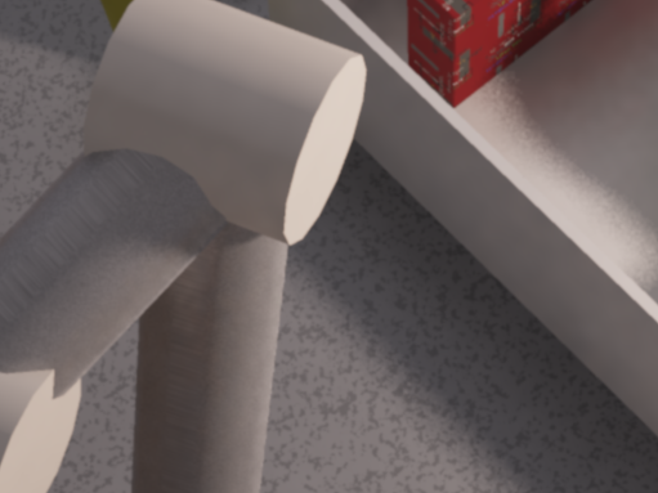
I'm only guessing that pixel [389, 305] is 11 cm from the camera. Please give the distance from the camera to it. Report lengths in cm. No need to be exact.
136
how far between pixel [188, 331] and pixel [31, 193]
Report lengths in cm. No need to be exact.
47
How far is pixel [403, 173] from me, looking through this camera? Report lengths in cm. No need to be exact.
138
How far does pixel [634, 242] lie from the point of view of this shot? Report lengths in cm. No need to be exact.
137
